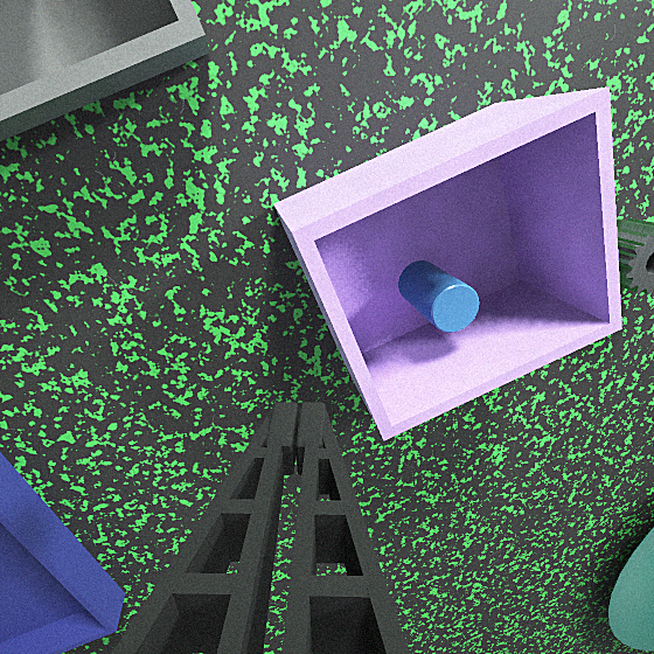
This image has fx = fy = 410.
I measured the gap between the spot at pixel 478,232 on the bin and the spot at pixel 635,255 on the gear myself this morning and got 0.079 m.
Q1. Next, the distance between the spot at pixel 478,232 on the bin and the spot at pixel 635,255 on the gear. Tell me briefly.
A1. From what you told me, 0.079 m.

